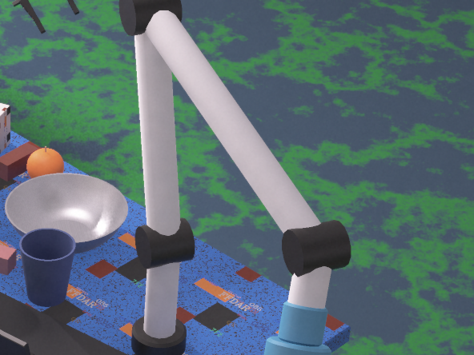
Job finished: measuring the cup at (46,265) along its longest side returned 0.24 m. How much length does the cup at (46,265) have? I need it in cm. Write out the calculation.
True span ≈ 24.0 cm (from the question)
So the length is 24.0 cm.
